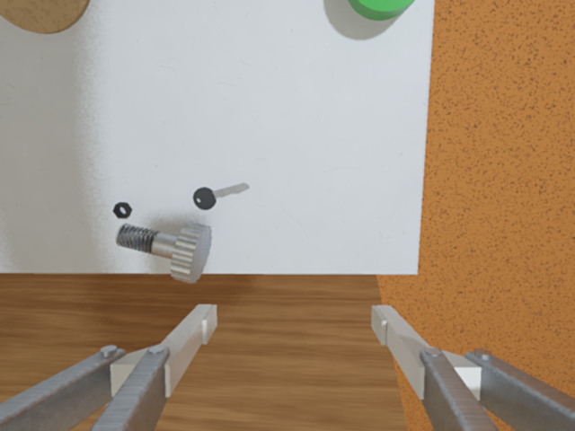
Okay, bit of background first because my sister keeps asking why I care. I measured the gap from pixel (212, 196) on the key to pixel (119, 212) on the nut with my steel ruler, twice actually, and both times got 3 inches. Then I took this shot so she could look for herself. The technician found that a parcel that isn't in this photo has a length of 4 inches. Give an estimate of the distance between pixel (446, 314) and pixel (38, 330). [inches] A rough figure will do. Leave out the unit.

37

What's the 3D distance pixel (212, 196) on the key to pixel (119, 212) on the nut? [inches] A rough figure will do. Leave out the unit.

3

